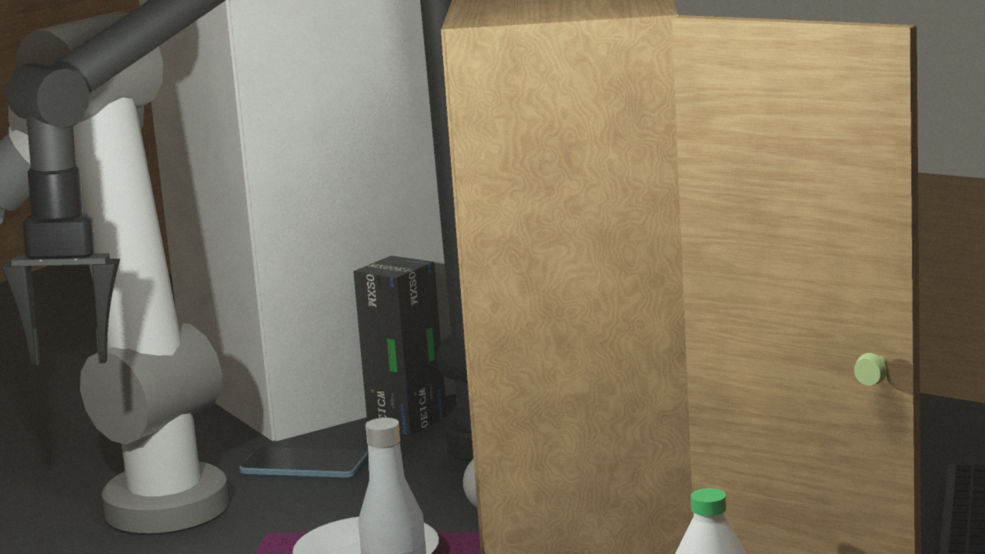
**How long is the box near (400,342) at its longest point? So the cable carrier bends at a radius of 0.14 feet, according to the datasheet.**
0.7 feet

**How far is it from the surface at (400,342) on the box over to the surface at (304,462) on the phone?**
0.6 feet

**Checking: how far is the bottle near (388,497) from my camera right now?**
6 feet

